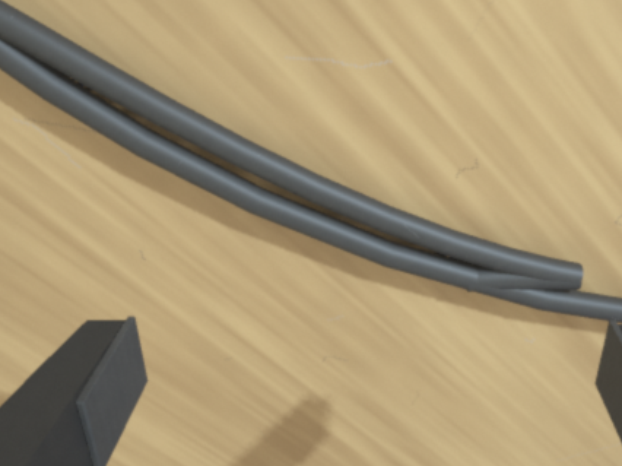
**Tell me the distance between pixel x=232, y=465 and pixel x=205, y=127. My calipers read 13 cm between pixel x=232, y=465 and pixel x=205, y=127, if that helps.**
13 cm

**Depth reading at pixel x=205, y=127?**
approximately 14.6 cm

